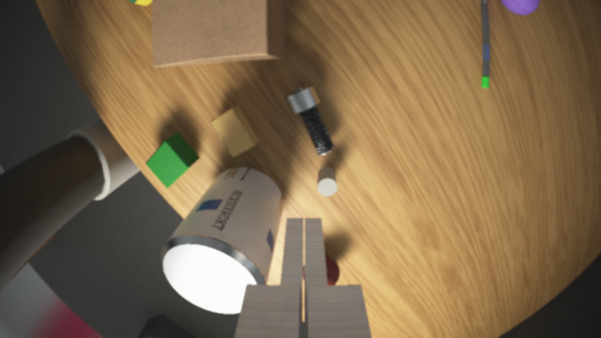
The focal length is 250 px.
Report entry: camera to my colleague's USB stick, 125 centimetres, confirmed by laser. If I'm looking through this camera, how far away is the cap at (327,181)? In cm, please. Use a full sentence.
The cap at (327,181) is at a depth of 21 centimetres.
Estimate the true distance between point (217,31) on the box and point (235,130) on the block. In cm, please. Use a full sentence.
From point (217,31) on the box to point (235,130) on the block it is 9 centimetres.
